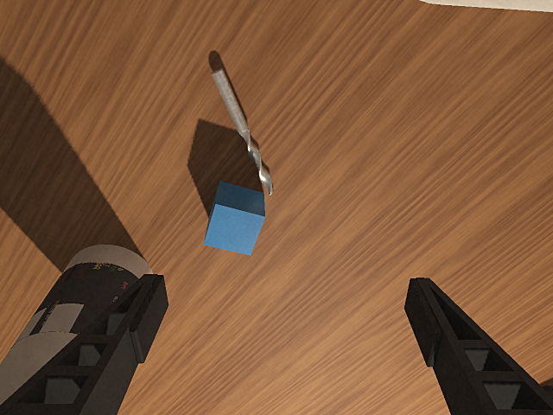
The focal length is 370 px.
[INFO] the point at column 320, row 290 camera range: 23 cm
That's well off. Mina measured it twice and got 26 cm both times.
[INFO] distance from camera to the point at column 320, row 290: 26 cm
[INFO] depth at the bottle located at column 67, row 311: 18 cm
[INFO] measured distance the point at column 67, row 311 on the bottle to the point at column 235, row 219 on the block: 9 cm
